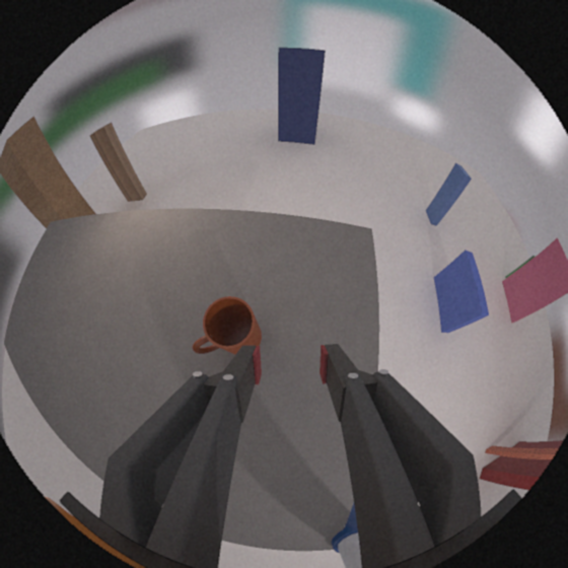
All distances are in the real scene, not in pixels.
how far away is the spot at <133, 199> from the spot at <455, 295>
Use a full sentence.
Between the spot at <455, 295> and the spot at <133, 199>, the distance is 3167 mm.
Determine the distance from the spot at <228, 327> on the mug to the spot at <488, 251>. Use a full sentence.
Measured in 3D, the distance from the spot at <228, 327> on the mug to the spot at <488, 251> is 2930 mm.
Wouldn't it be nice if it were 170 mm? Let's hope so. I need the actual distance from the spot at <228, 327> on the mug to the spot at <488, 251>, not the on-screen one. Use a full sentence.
A string stretched from the spot at <228, 327> on the mug to the spot at <488, 251> would measure 2930 mm.
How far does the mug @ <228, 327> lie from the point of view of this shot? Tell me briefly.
The camera depth at the mug @ <228, 327> is 329 mm.
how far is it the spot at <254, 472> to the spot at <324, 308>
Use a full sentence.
From the spot at <254, 472> to the spot at <324, 308> it is 319 mm.
